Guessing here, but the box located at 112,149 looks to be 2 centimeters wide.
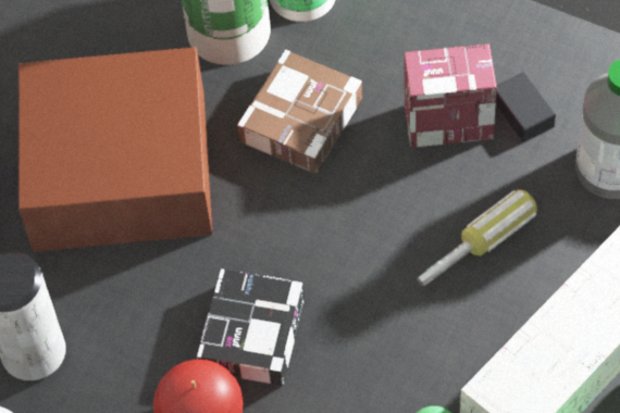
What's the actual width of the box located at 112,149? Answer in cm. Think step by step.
Depth ≈ 169.8 cm
Opposite edges: (18, 158), (206, 141)
Span in the image = √((206 - 18)² + (158 - 141)²) = 189 px
Focal length ≈ 2010 px
Real span = depth × span in the image / focal length = 169.8 × 189 / 2010 = 16.0 cm
